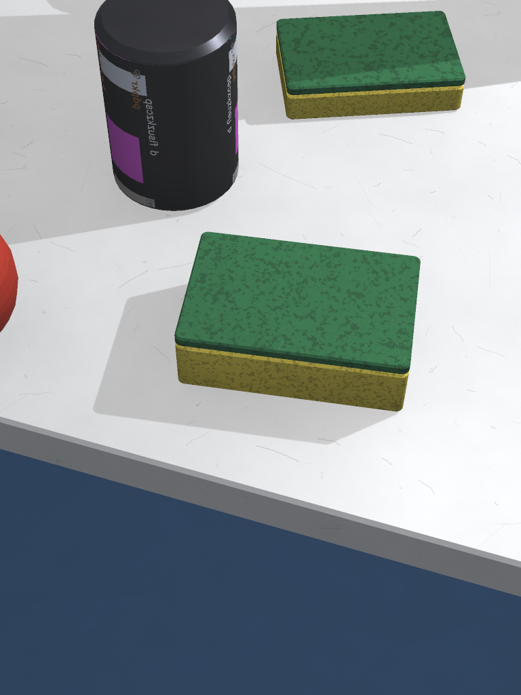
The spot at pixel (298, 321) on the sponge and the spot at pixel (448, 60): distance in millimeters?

242 mm

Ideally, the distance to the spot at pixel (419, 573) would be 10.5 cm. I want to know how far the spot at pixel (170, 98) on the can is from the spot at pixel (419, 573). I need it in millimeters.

1057 mm

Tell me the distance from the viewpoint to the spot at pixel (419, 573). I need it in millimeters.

1511 mm

